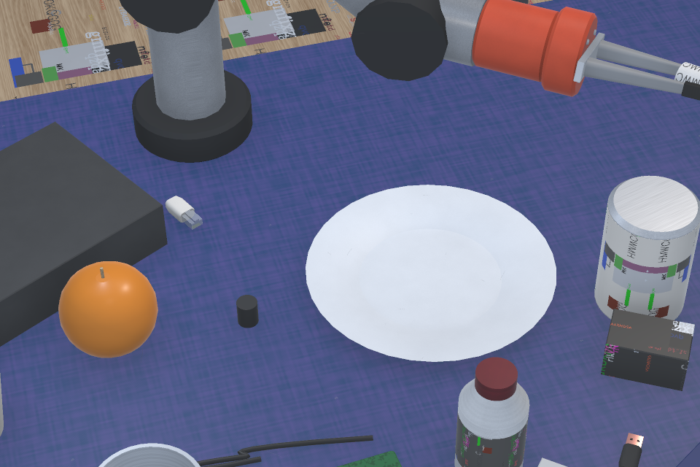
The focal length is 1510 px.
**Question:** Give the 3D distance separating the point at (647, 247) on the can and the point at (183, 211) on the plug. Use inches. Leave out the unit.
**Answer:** 16.2

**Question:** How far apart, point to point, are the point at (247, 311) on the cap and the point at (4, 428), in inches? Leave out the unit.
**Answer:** 8.4

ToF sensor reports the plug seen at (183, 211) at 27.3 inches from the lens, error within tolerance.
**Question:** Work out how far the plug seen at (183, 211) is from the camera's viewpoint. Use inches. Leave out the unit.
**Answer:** 27.3

